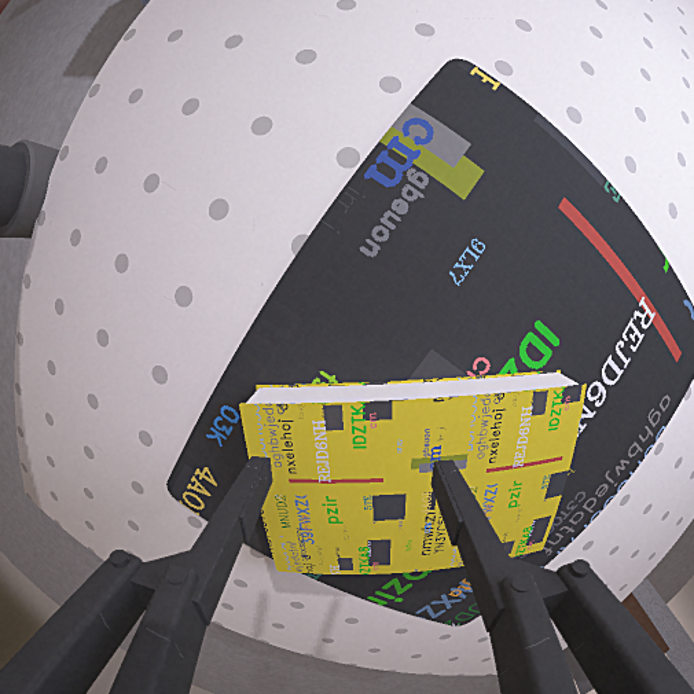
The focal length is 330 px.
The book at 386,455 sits 16.8 centimeters from the camera.
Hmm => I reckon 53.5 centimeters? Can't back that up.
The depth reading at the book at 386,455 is 16.8 centimeters.
